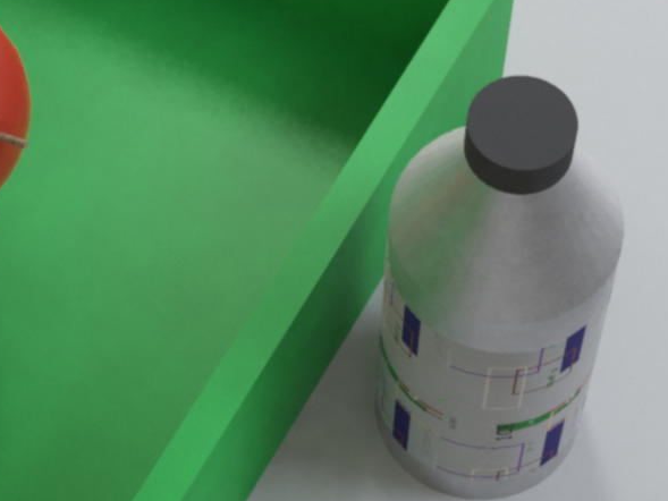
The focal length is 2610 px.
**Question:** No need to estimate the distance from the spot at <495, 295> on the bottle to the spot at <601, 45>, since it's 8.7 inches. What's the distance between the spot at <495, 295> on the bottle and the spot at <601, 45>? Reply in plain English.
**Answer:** Based on your figure, 8.7 inches.

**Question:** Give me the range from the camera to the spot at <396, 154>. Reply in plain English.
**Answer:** It's 32.1 inches away.

